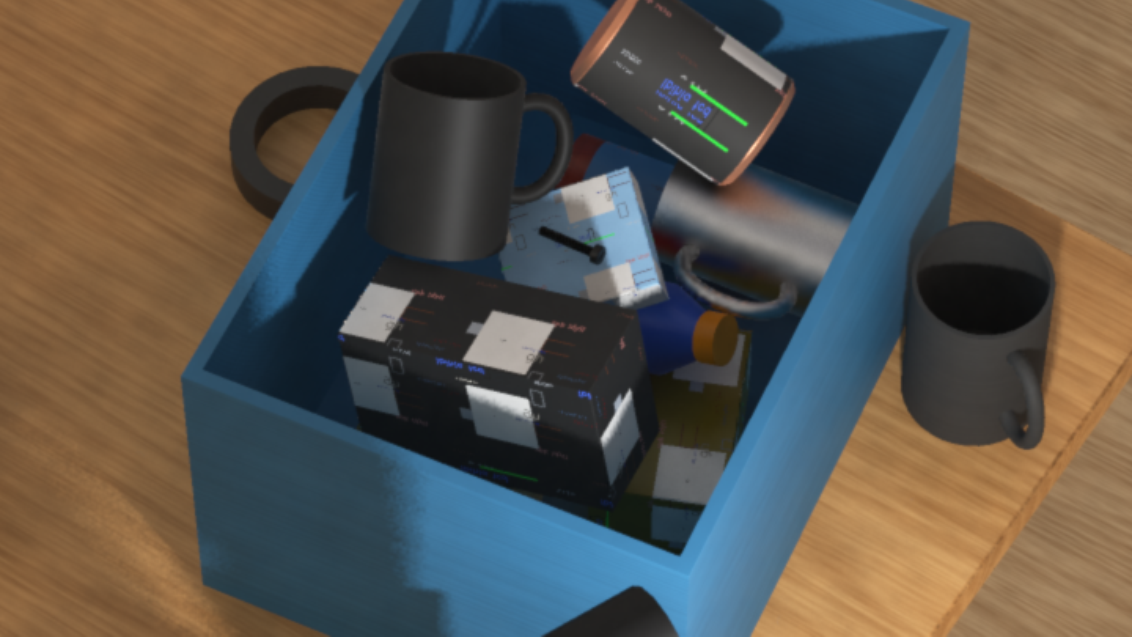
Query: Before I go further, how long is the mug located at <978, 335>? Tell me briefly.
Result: That's around 0.14m.
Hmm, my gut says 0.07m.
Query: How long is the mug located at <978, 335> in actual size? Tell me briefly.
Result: Somewhere around 0.14m.
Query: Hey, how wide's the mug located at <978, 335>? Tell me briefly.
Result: That'd be about 0.08m.
